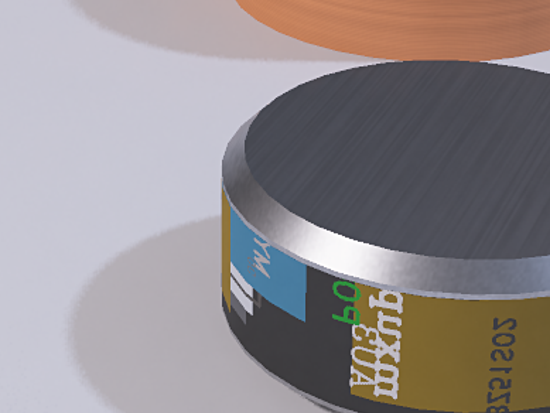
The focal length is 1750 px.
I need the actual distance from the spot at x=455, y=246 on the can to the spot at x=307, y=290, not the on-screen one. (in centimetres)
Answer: roughly 2.6cm
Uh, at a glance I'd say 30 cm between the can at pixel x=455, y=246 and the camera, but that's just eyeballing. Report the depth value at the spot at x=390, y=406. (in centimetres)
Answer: roughly 28.7cm
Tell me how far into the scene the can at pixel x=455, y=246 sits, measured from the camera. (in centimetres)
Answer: roughly 27.9cm
